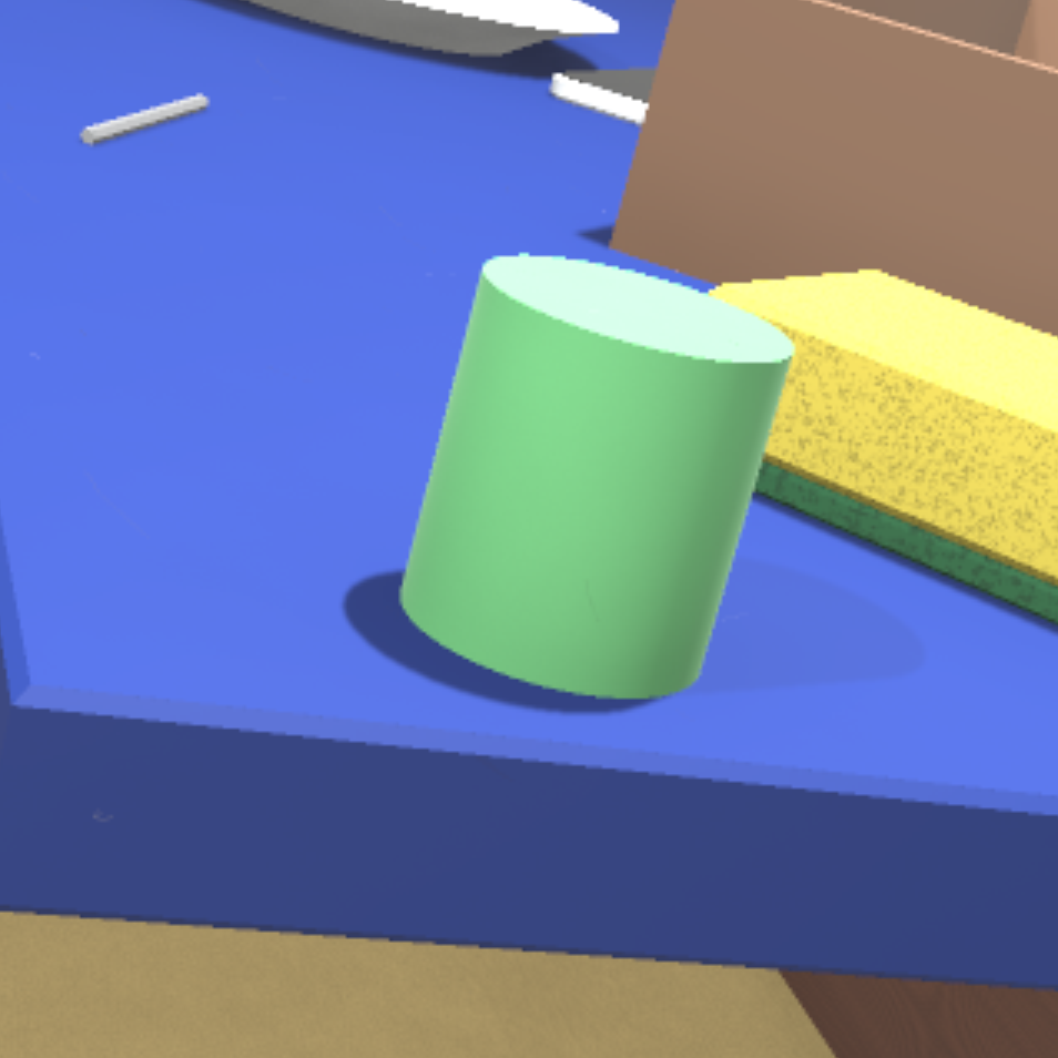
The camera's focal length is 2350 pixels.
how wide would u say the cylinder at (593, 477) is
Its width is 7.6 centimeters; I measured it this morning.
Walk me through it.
Real size = 7.6 cm (your figure)
No estimate is needed, so the answer is 7.6 cm.
